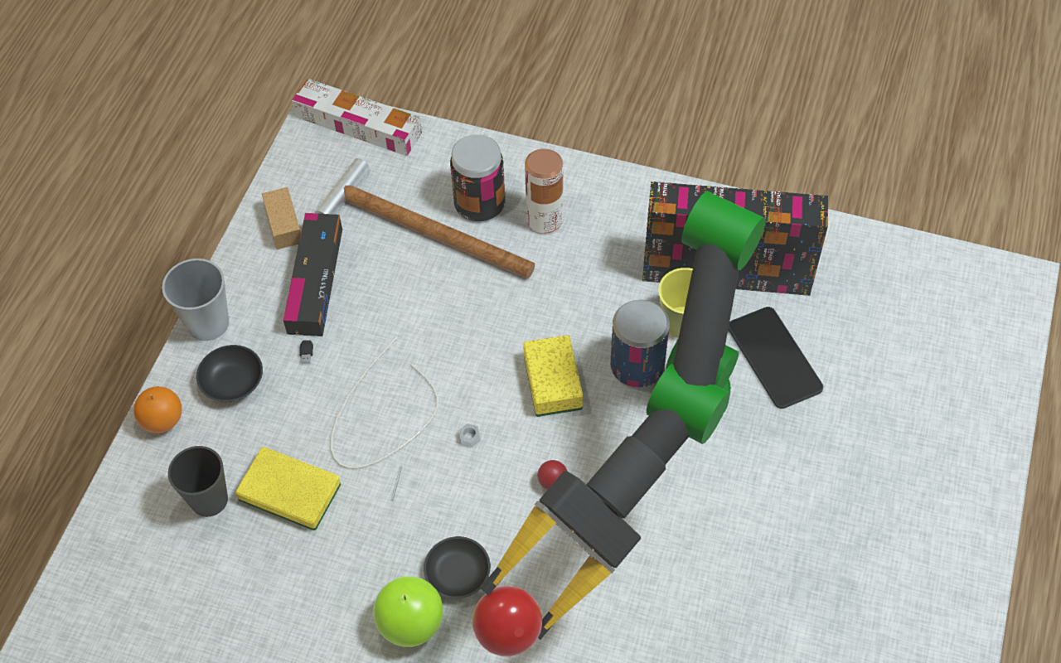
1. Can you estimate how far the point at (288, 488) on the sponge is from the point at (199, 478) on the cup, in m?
0.12 meters
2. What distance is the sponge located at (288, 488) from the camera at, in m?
1.84 meters
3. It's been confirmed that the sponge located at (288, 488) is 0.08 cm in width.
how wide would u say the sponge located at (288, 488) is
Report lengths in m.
I think there's been a mix-up: it looks like 0.08 meters, not 0.08 cm.
